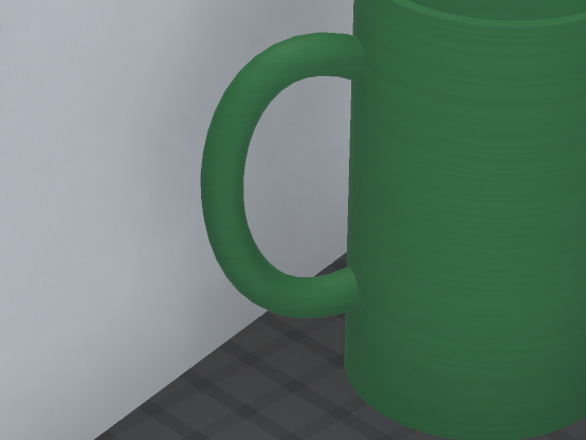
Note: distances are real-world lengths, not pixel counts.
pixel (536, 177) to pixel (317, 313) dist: 7 centimeters
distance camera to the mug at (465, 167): 55.8 centimeters
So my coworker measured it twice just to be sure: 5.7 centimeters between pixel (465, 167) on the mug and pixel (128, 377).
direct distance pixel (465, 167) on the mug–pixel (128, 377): 5.7 centimeters
